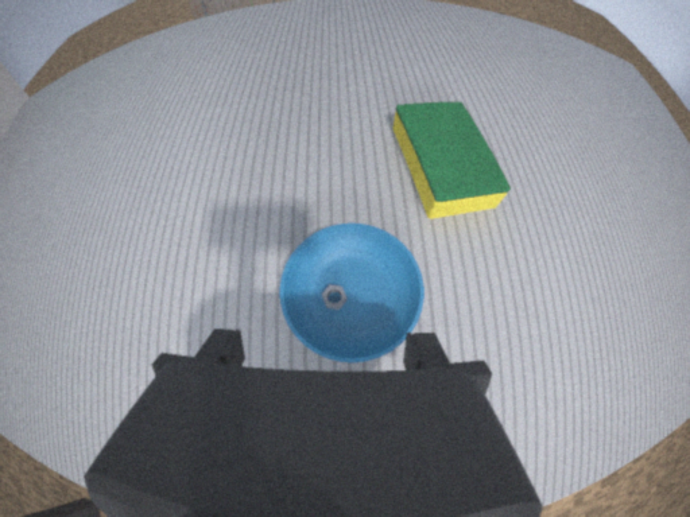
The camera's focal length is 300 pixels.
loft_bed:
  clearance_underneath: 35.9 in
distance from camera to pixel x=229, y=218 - 10.1 in
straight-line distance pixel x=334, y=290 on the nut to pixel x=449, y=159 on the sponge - 5.7 in
